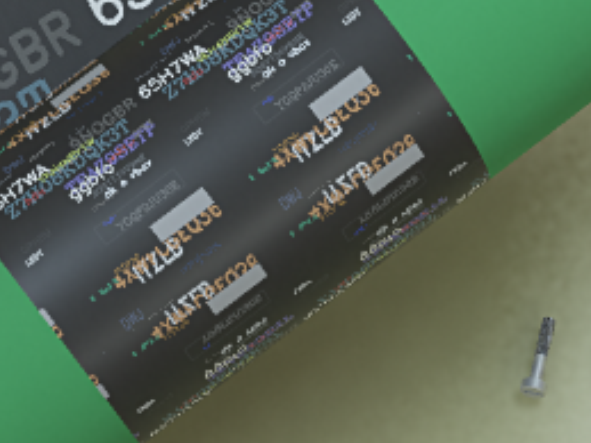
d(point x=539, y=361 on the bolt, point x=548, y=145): 2.9 inches
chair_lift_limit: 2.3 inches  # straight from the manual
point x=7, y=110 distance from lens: 44.8 inches
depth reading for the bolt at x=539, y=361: 46.7 inches
